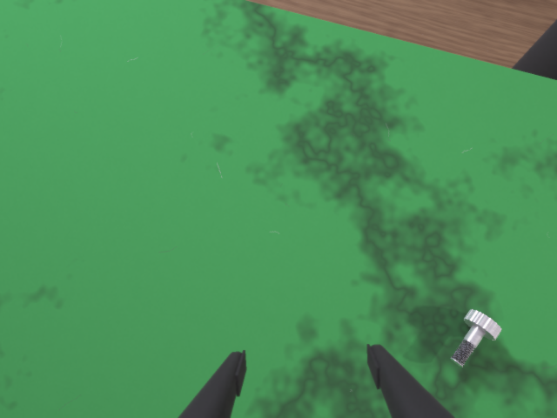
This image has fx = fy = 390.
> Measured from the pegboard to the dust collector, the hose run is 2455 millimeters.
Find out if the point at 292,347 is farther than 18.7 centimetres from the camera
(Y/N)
Y.
